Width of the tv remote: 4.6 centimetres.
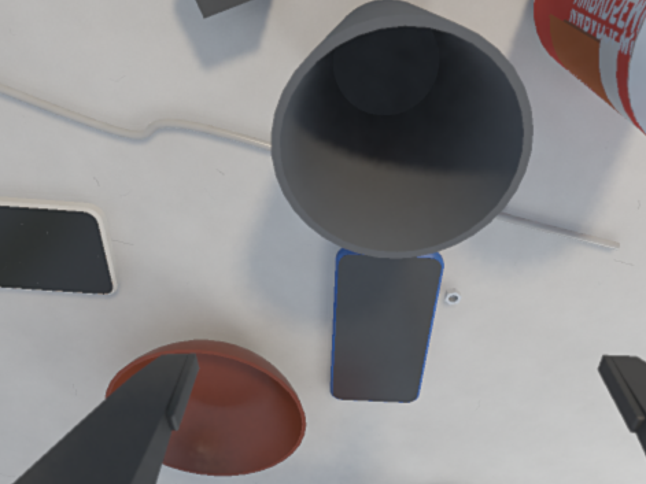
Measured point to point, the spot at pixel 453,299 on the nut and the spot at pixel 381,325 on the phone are 5.1 centimetres apart.
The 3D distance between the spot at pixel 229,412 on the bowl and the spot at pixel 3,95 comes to 27.1 centimetres.
